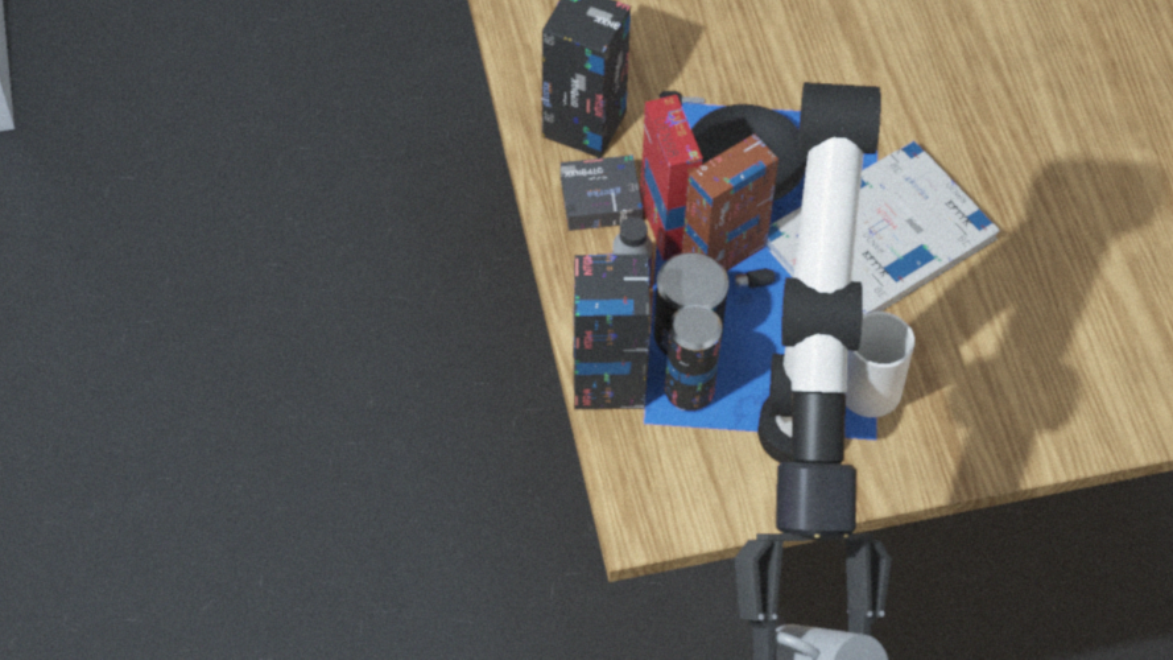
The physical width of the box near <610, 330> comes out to 8 centimetres.
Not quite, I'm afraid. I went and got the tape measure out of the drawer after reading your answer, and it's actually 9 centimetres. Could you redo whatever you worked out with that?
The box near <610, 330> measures 9 centimetres across.
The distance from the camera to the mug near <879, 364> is 284 centimetres.
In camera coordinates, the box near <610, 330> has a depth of 278 centimetres.
